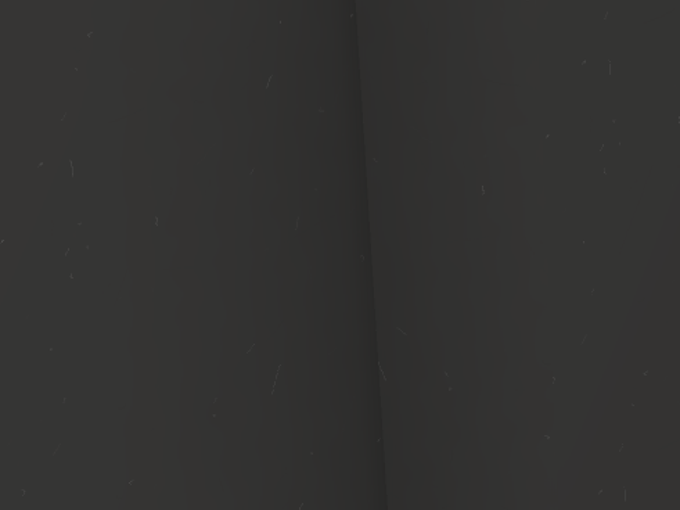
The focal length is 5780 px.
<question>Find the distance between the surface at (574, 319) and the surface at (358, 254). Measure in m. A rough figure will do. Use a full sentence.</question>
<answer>A string stretched from the surface at (574, 319) to the surface at (358, 254) would measure 0.03 meters.</answer>
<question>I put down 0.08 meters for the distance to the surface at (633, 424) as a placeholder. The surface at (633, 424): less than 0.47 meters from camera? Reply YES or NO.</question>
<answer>NO</answer>
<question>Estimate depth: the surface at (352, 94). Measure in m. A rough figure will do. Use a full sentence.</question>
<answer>The surface at (352, 94) has a depth from the camera of 0.62 meters.</answer>
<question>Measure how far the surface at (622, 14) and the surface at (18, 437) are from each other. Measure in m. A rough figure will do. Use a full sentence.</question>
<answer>The vector from the surface at (622, 14) to the surface at (18, 437) has a length of 0.08 meters.</answer>
